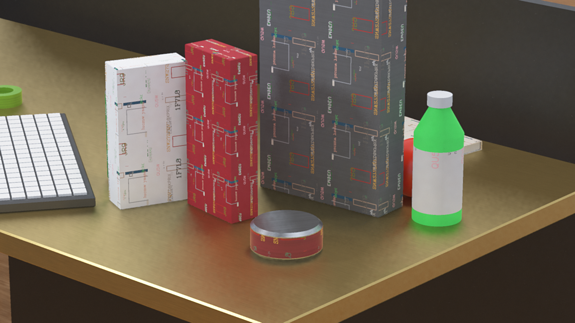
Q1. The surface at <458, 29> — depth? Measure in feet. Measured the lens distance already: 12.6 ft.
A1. From what you told me, 12.6 ft.

